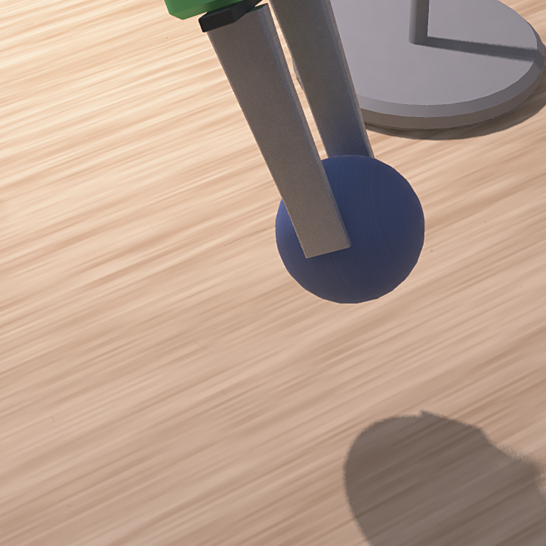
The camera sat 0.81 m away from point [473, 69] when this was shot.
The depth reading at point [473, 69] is 0.81 m.
